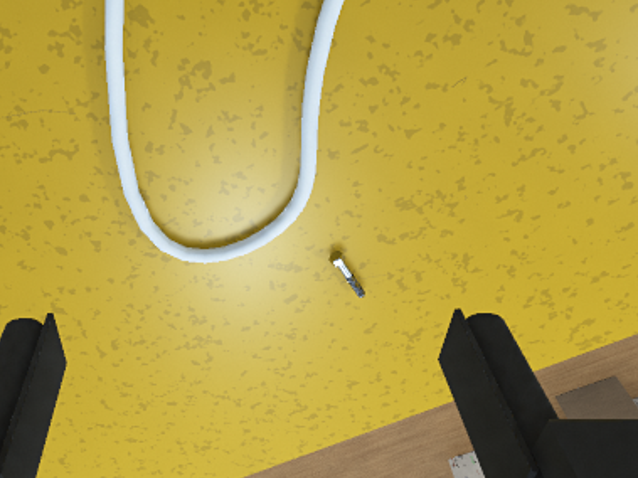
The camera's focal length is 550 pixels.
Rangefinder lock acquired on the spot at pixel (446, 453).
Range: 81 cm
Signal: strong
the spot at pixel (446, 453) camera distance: 81 cm
